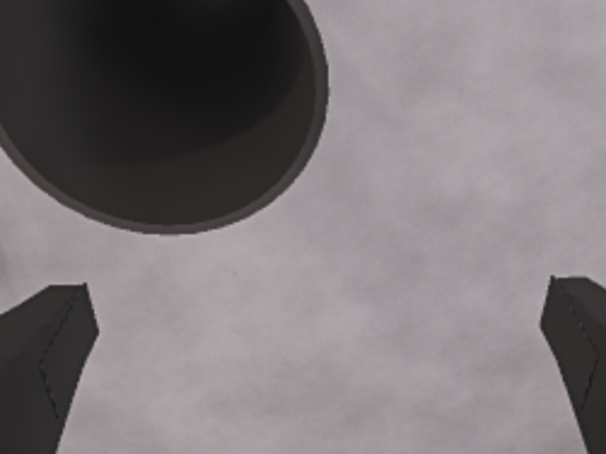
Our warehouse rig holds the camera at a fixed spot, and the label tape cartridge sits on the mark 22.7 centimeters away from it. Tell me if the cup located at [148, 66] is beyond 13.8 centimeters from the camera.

yes

